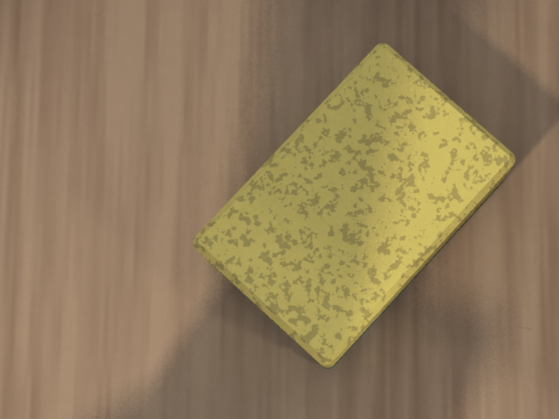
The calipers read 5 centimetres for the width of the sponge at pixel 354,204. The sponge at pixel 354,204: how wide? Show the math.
True span = 5.0 cm, as given
There's nothing to calculate: the width is 5.0 cm.
